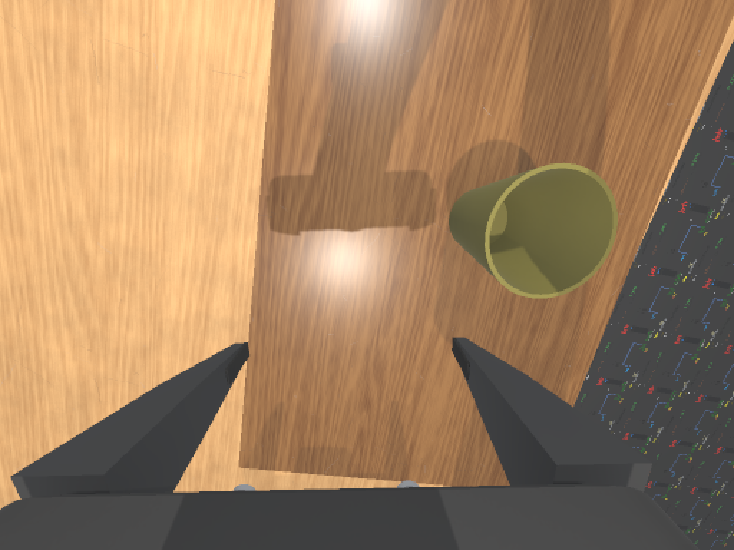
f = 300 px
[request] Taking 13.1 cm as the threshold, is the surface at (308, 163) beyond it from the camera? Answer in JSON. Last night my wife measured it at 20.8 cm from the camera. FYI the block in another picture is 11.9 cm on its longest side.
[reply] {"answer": true}
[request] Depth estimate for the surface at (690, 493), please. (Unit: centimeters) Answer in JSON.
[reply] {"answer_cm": 129.1}
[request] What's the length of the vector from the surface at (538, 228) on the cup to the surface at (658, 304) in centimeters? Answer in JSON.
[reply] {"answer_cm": 124.2}
